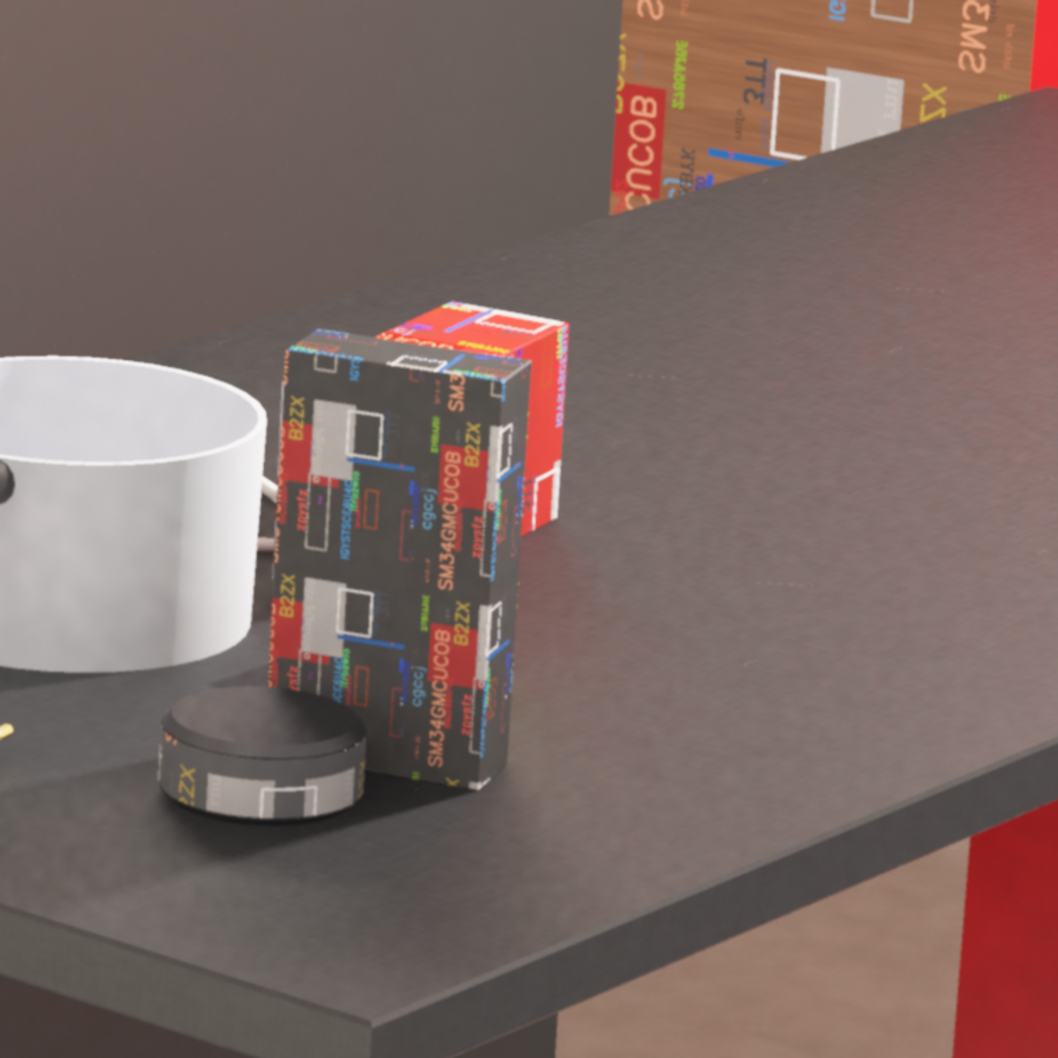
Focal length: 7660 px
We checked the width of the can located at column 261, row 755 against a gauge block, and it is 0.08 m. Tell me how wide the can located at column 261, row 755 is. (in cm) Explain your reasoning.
Actual span = 8.0 cm (from the question)
So the width is 8.0 cm.
